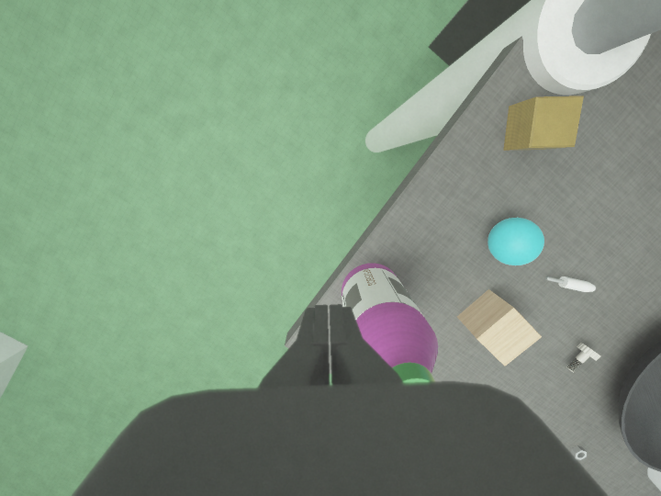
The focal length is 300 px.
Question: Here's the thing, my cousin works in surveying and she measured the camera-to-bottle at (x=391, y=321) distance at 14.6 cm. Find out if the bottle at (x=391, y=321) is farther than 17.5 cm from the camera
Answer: No

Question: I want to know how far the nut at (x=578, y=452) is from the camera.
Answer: Depth: 27.4 cm.

